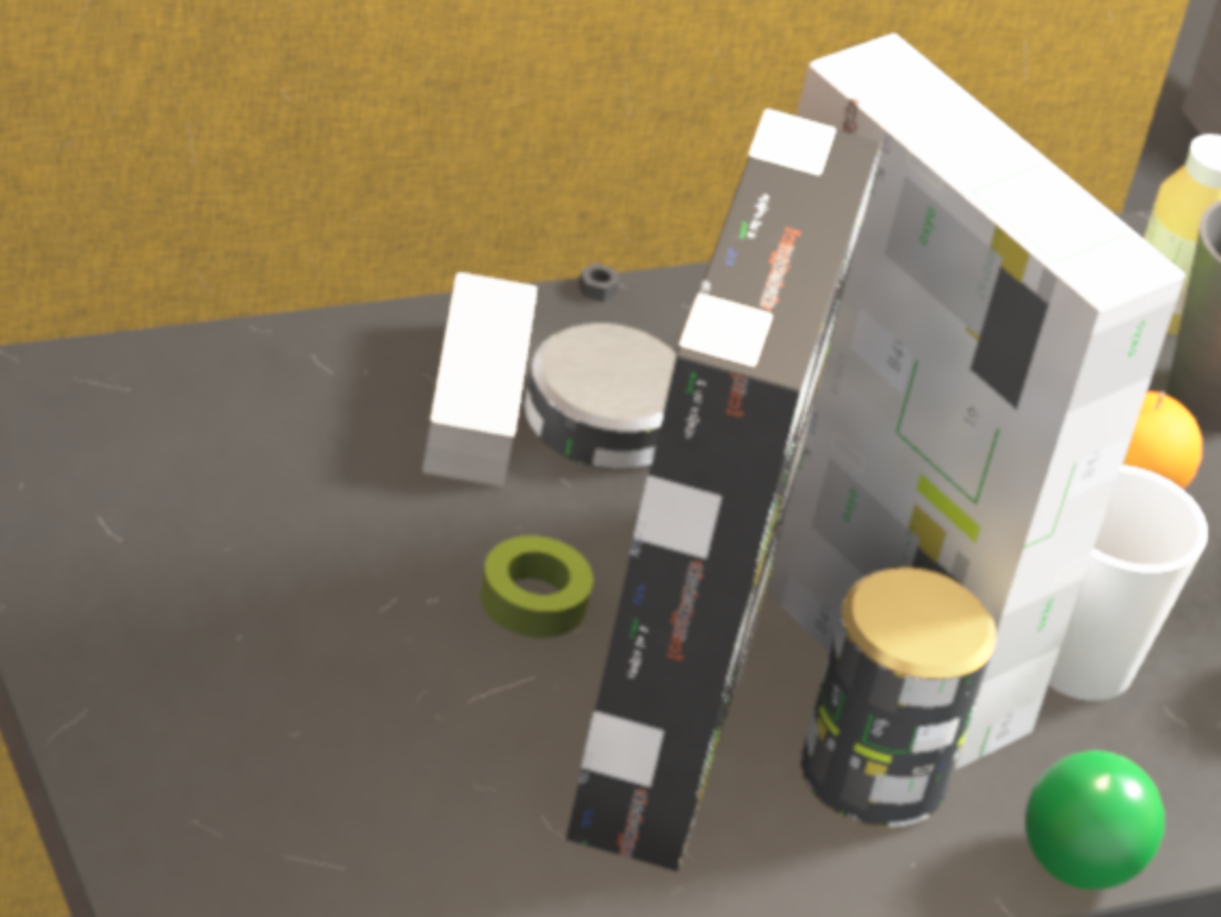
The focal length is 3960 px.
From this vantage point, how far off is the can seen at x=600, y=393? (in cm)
206 cm
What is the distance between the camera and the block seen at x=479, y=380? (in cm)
205 cm
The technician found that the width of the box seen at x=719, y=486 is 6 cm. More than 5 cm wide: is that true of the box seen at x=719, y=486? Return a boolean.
true
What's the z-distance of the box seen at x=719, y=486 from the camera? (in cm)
167 cm
